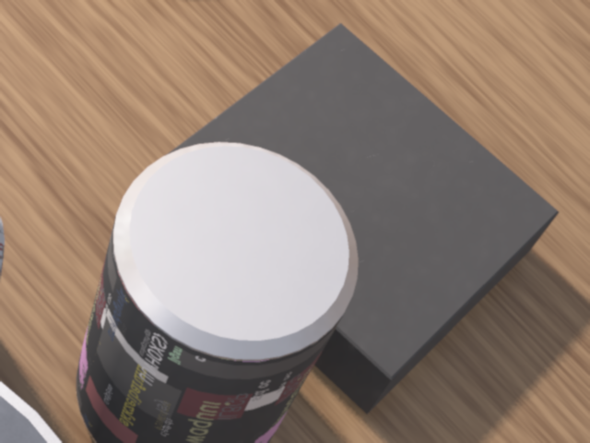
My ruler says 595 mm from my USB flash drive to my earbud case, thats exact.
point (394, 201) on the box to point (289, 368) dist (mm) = 134
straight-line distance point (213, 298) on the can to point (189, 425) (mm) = 57
